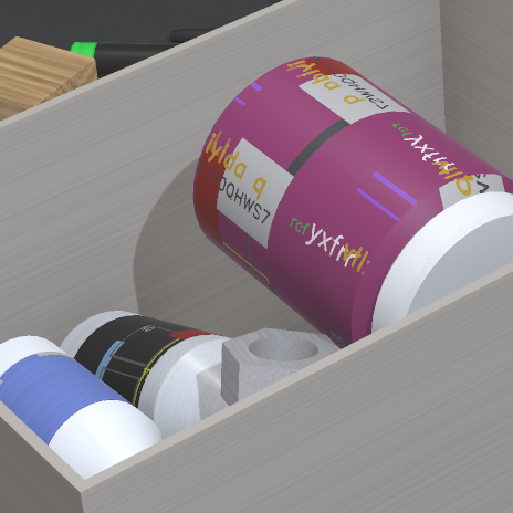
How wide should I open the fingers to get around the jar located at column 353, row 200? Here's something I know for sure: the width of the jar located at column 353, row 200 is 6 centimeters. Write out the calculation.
Physical span = 6.0 cm (your figure)
No estimate is needed, so the answer is 6.0 cm.
